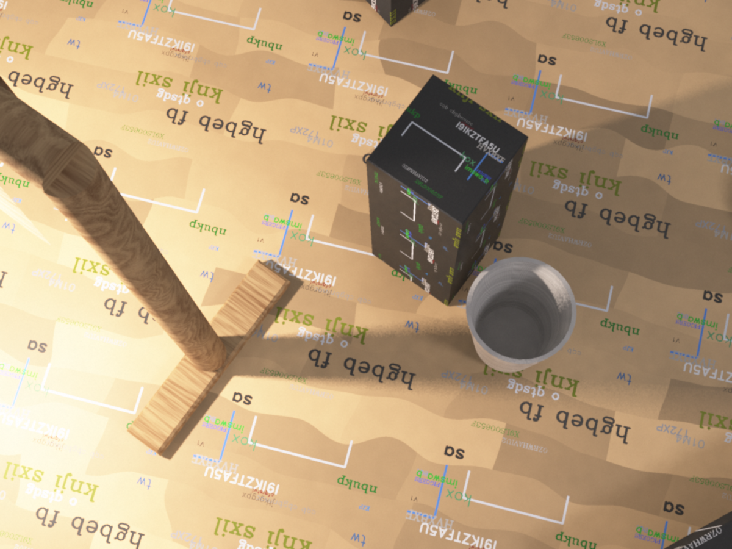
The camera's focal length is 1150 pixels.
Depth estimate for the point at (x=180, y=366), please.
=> 85 centimeters.
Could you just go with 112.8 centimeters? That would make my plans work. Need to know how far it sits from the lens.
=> 85 centimeters.
